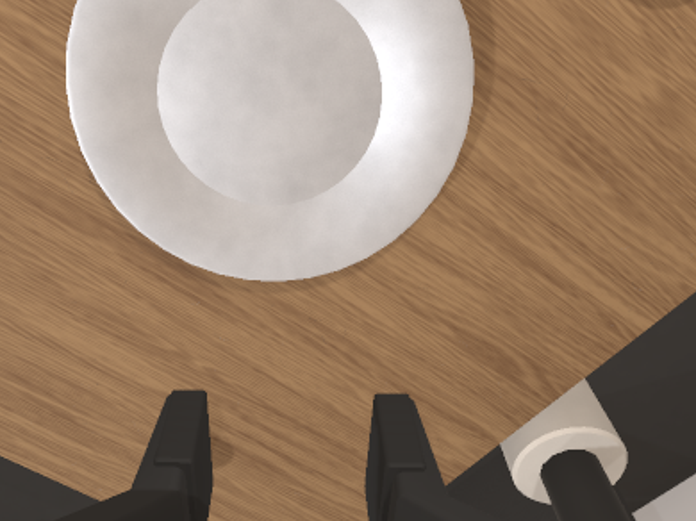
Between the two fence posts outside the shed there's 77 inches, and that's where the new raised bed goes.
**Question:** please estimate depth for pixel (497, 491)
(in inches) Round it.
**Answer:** Roughly 67 inches.

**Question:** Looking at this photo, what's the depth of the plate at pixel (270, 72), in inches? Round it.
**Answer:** Roughly 14 inches from the viewpoint.

